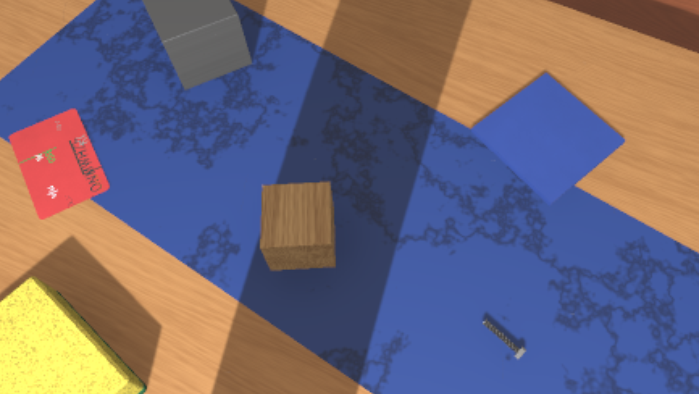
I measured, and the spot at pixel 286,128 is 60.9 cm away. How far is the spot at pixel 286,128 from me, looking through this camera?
That's 60.9 cm.
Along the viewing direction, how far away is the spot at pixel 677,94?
That's 60.9 cm.
